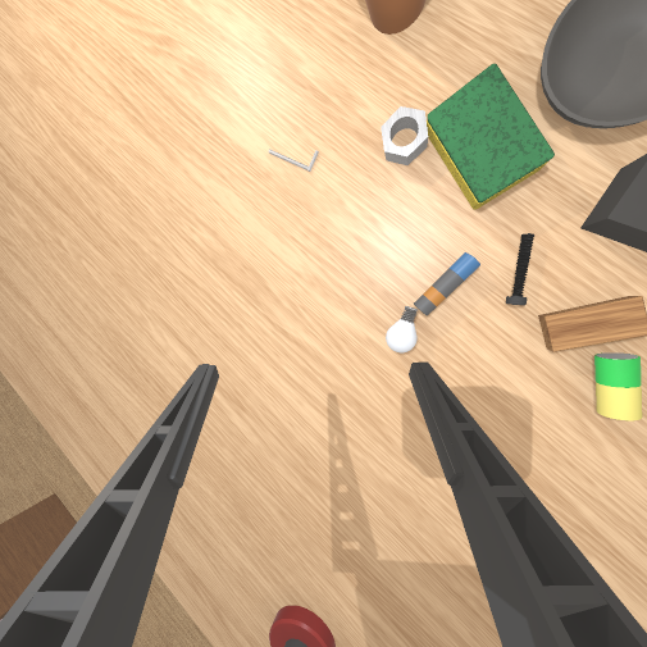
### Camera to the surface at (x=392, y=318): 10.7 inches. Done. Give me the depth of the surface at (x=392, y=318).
10.7 inches

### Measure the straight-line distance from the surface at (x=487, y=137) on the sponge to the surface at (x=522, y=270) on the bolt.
About 4 inches

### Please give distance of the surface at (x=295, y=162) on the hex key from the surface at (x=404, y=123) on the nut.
About 4 inches

